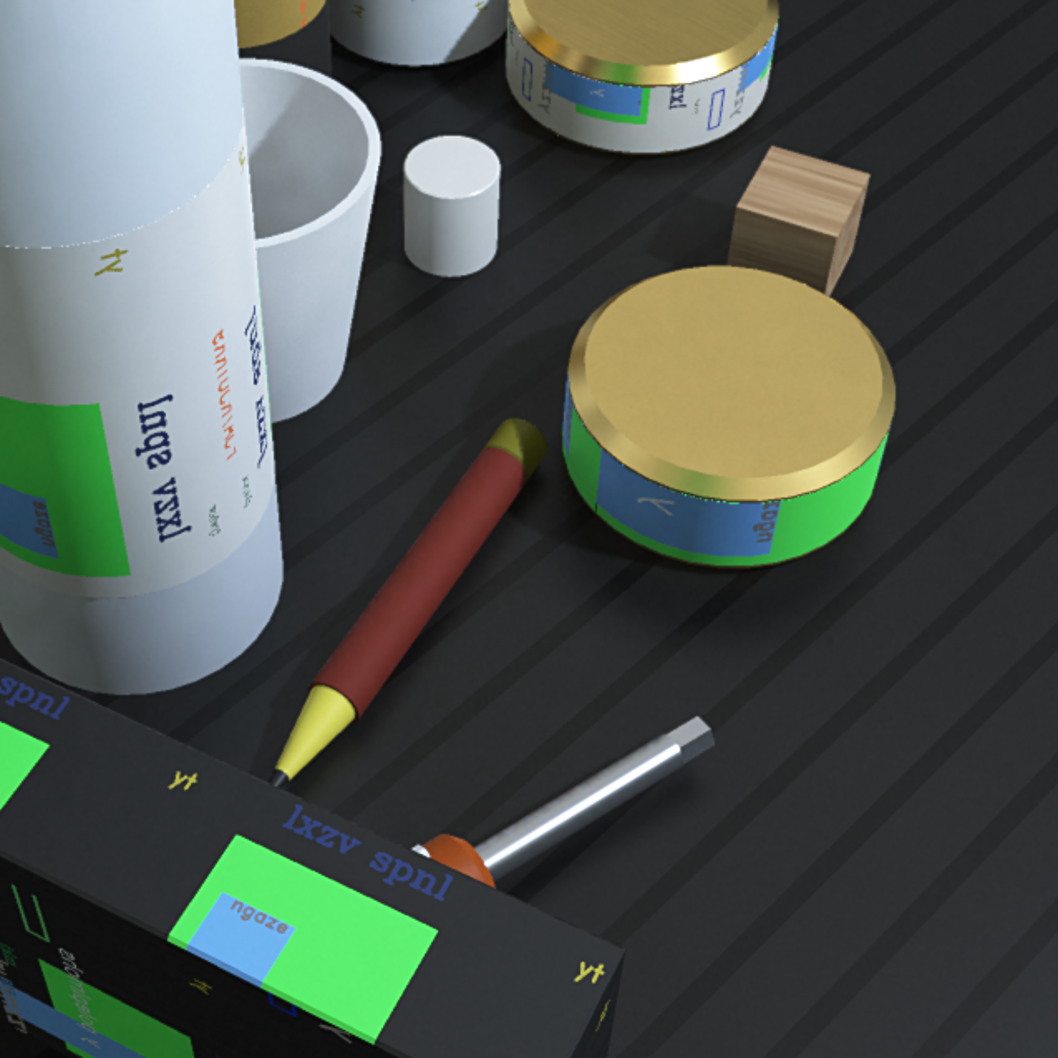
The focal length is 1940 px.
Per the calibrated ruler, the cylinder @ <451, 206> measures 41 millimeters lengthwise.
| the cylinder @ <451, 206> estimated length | 41 millimeters |
